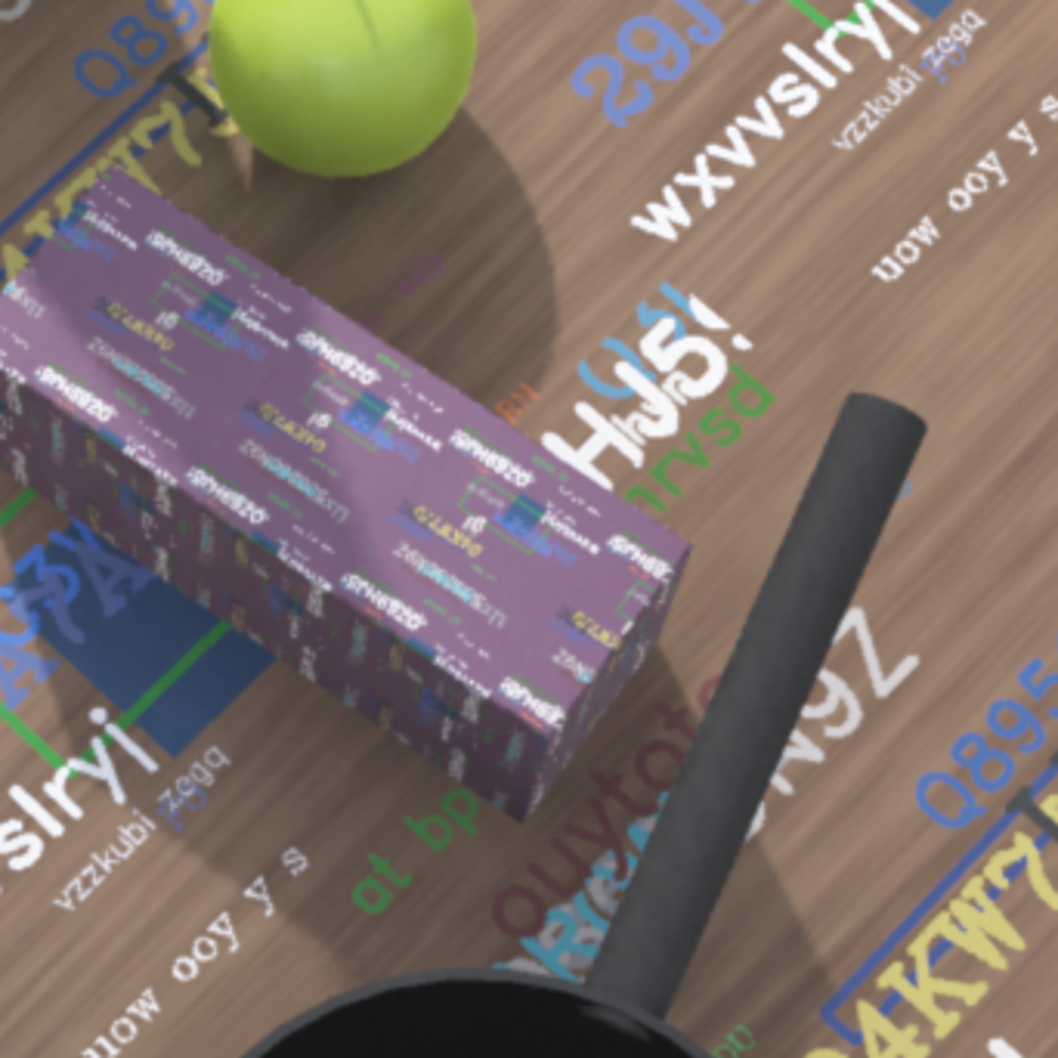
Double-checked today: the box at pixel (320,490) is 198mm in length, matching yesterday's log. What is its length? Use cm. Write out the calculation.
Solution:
Physical size ≈ 19.8 cm (as stated)
So the length is 19.8 cm.
